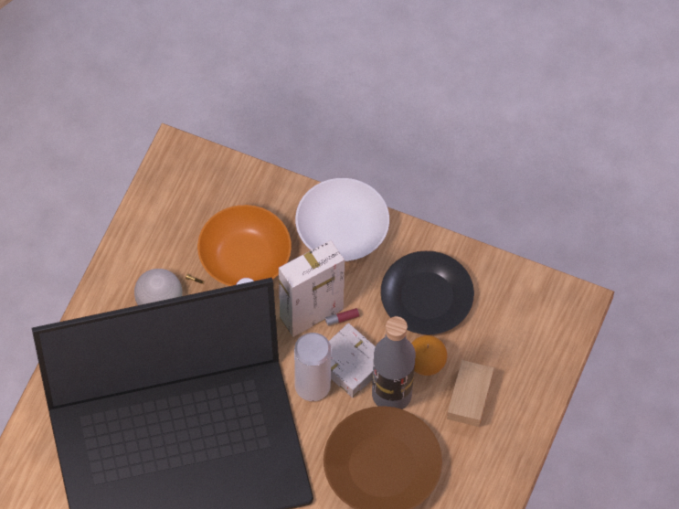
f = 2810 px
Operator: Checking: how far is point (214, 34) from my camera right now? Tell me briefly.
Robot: Along the camera's viewing axis, point (214, 34) is 17.4 ft out.
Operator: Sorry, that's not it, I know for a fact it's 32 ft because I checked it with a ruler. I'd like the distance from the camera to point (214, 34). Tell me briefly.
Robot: The scene depth at point (214, 34) is 32 ft.
